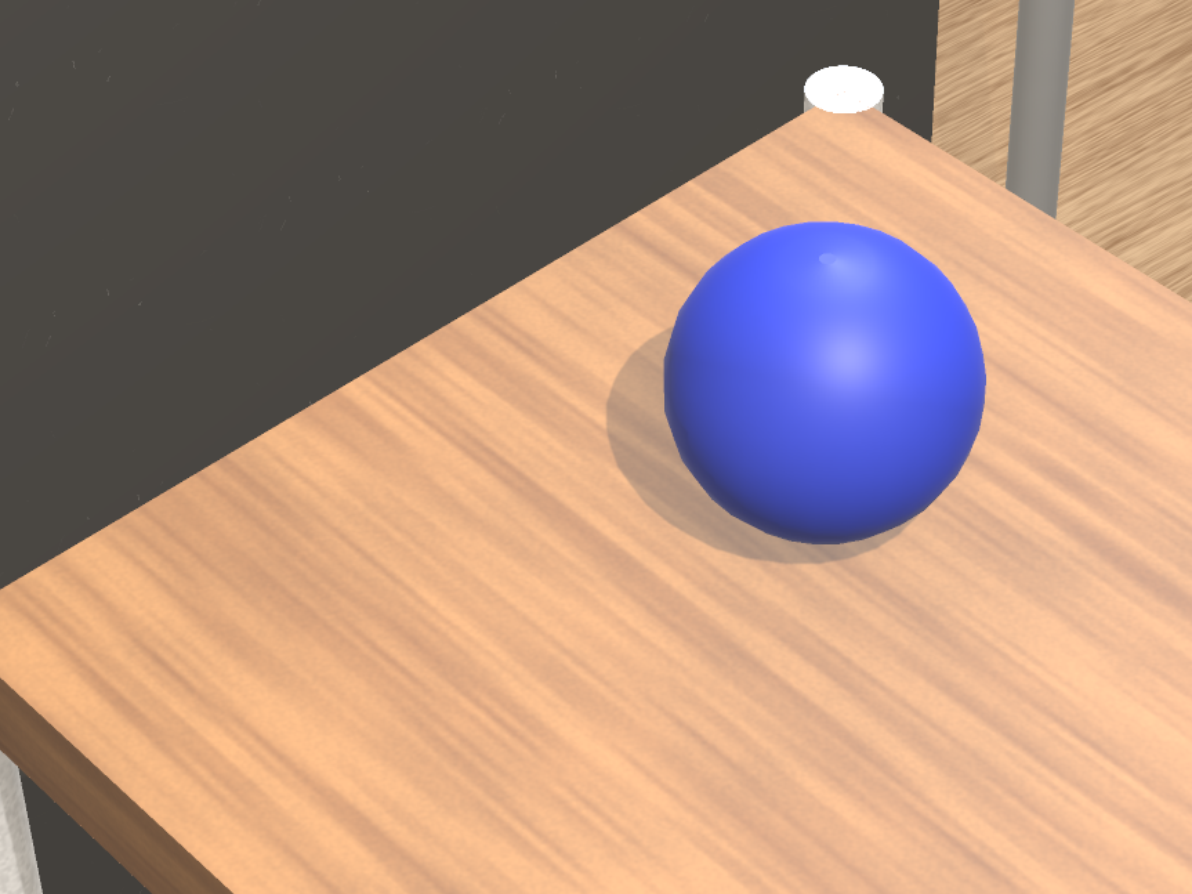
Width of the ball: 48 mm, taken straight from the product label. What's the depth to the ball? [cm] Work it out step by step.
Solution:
Actual span ≈ 4.8 cm, as given
Opposite edges: (665, 382), (985, 382)
Span in the image = 985 - 665 = 320 px
Focal length ≈ 3510 px
Distance from the camera = focal length * actual span / span in the image = 3510 * 4.8 / 320 = 52.6 cm
